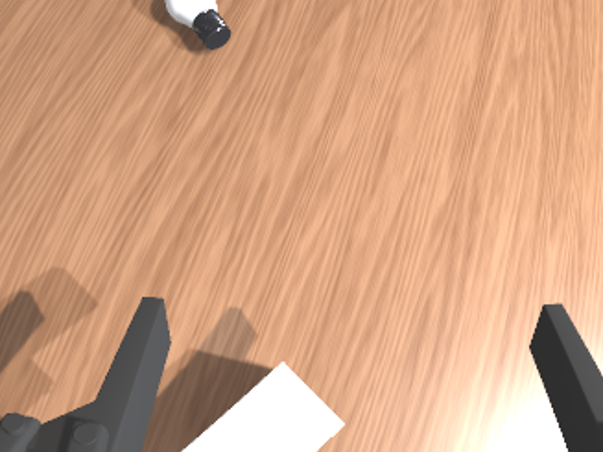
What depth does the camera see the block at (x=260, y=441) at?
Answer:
211 mm
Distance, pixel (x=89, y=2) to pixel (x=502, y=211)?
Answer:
277 mm
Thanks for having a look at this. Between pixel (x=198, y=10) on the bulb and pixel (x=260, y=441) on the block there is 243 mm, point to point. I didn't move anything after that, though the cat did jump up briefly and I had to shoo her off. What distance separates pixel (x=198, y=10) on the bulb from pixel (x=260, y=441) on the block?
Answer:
243 mm
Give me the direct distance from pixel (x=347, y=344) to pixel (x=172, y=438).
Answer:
99 mm
